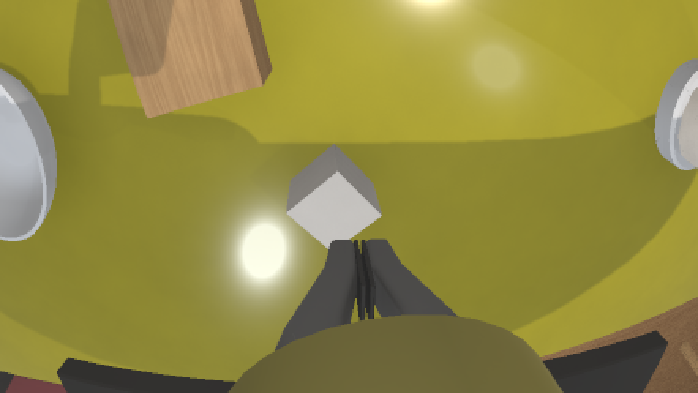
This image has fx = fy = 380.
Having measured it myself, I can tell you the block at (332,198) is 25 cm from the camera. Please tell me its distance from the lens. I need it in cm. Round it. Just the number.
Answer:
25
